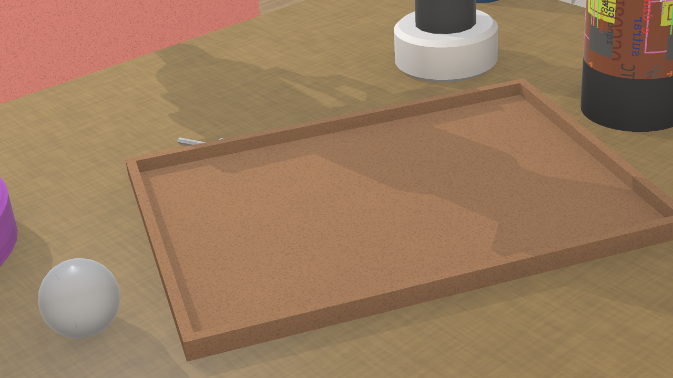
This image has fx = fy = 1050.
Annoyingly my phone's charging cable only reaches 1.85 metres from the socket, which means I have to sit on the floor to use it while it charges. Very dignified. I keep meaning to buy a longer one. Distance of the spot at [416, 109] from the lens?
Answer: Approx. 0.767 metres.
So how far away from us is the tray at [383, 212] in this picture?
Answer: Approx. 0.655 metres.
